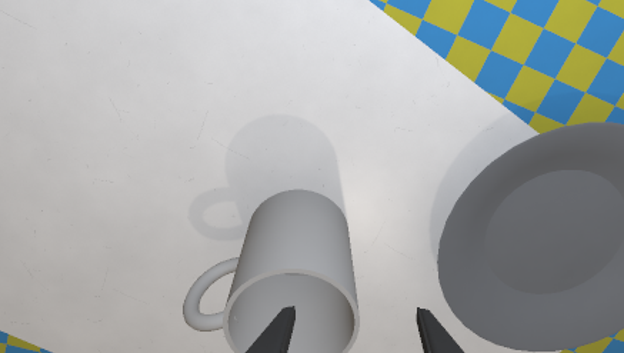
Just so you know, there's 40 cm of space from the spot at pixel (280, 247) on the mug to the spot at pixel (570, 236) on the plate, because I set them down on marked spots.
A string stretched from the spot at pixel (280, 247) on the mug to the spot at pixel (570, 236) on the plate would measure 40 cm.
